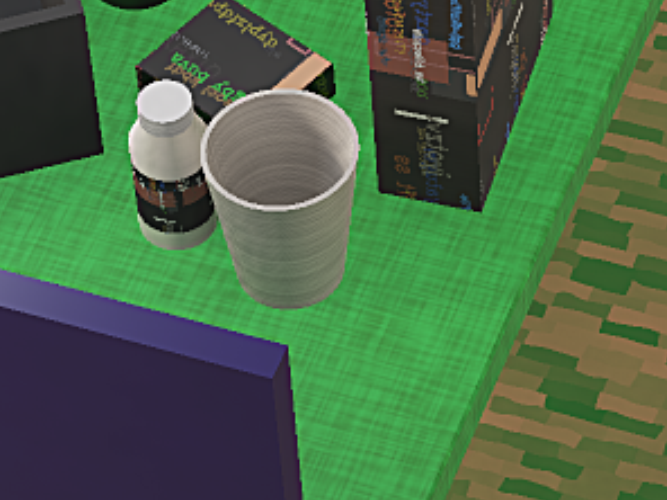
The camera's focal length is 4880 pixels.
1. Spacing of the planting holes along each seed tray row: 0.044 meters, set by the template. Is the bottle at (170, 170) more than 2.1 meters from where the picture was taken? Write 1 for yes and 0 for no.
1
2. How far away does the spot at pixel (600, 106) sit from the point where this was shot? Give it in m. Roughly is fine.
2.8 meters
